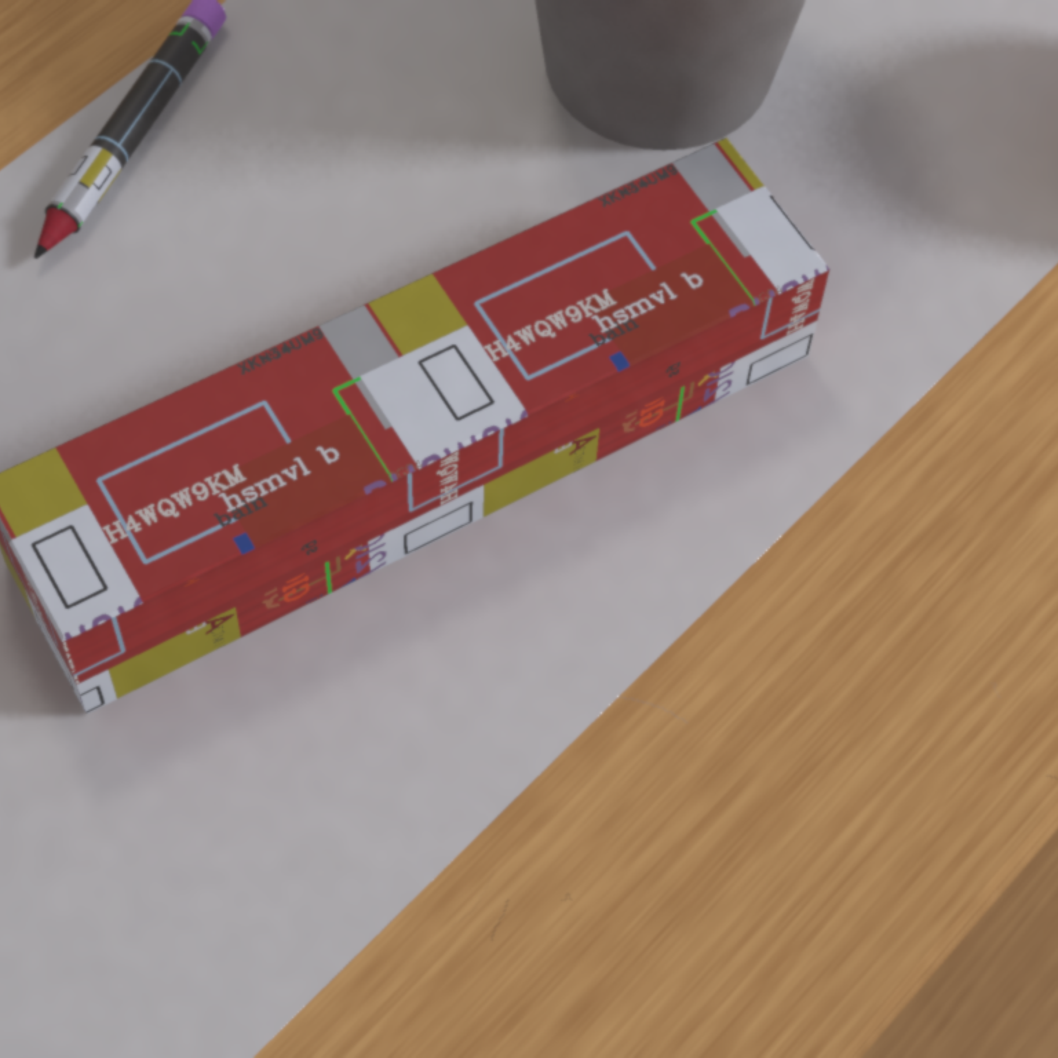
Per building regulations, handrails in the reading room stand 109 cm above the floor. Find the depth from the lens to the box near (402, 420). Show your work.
Real size ~ 5.8 cm
Edge pixels: (363, 305), (470, 523)
Size in pixels = sqrt((470 - 363)**2 + (523 - 305)**2) = 243 px
Focal length ~ 2300 px
Distance from the camera = focal length * real size / size in pixels = 2300 * 5.8 / 243 = 54.9 cm
